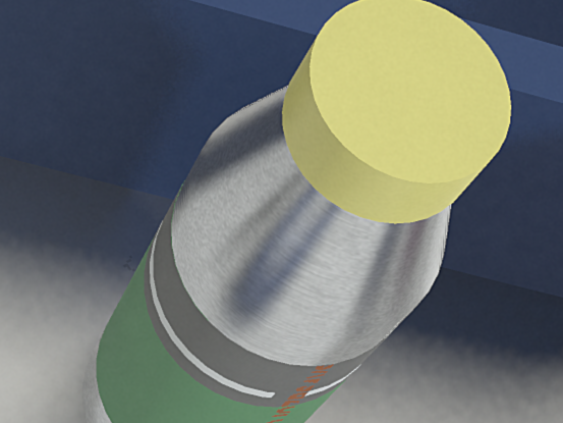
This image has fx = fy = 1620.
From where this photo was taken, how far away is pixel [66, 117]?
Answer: around 33.6 centimetres
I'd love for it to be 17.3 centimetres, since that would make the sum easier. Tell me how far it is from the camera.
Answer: around 33.6 centimetres
